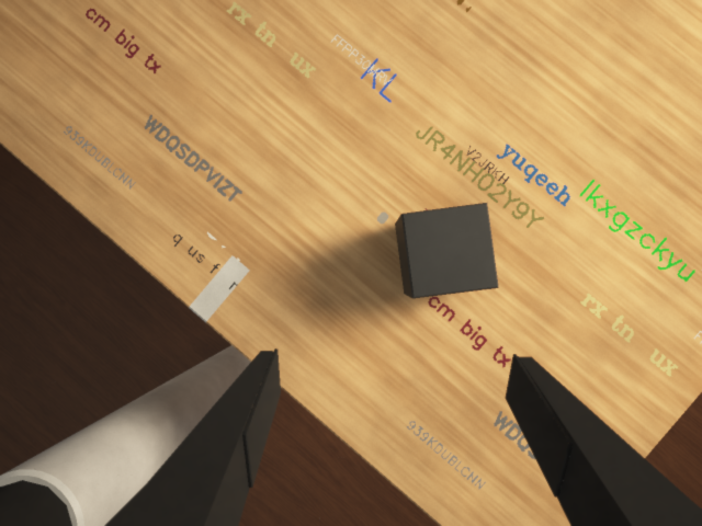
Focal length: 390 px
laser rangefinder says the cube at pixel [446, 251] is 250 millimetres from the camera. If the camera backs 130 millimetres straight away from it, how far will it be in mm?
380 millimetres.
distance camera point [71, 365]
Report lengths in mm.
1189 millimetres.
